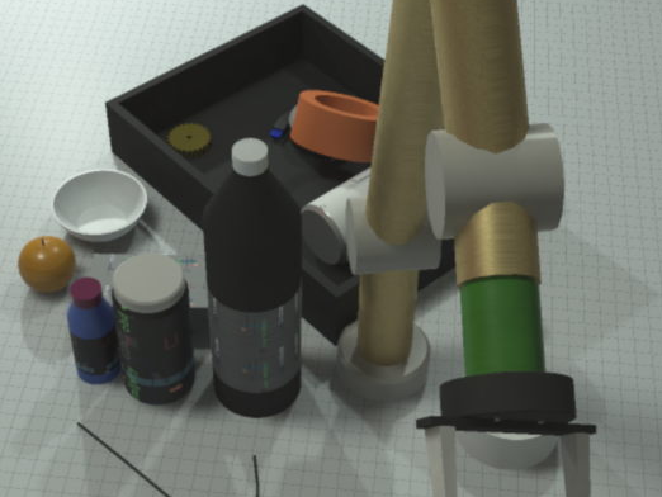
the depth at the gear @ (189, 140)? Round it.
It's roughly 160 cm from the lens.

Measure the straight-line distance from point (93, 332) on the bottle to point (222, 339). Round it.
It comes to 13 cm.

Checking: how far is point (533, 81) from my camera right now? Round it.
Approximately 171 cm.

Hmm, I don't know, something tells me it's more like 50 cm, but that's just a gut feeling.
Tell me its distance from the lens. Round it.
Approximately 171 cm.

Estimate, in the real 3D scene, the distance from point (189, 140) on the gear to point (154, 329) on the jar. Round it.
Roughly 40 cm.

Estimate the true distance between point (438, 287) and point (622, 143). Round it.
It's about 34 cm.

